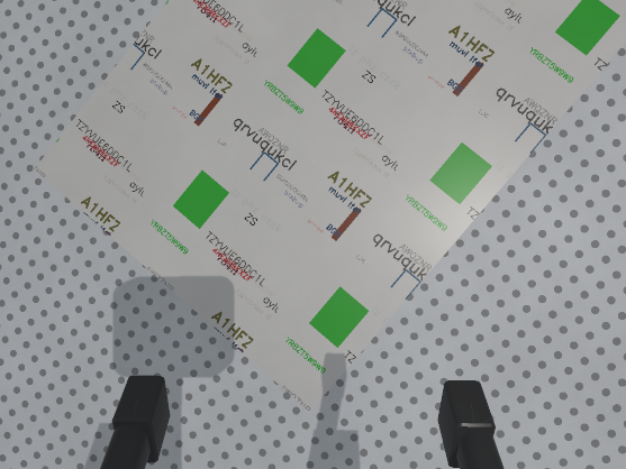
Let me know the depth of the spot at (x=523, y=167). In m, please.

0.309 metres

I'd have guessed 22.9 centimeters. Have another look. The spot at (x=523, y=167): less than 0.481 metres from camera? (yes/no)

yes

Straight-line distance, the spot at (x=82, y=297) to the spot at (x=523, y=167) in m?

0.253 metres

